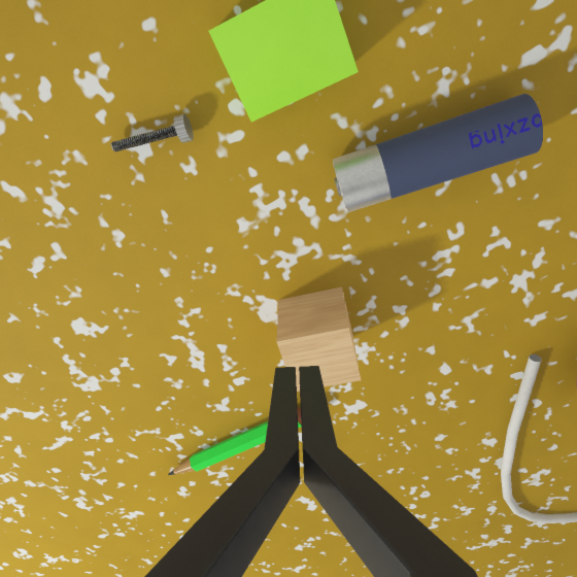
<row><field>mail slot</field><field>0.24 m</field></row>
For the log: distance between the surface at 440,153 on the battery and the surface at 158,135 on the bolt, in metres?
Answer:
0.102 m
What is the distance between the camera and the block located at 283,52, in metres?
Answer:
0.14 m
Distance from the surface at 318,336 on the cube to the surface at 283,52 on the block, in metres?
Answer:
0.106 m
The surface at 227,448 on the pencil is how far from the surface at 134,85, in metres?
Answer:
0.196 m
